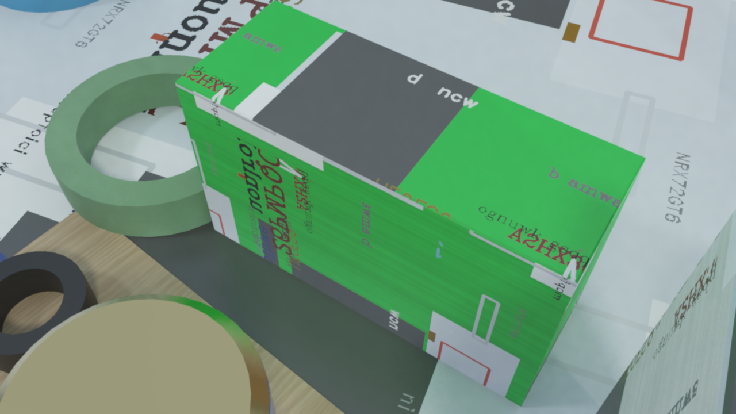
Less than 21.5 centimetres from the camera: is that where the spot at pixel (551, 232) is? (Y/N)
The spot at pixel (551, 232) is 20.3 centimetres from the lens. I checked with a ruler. Y
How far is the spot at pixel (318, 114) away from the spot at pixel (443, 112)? about 4.1 centimetres
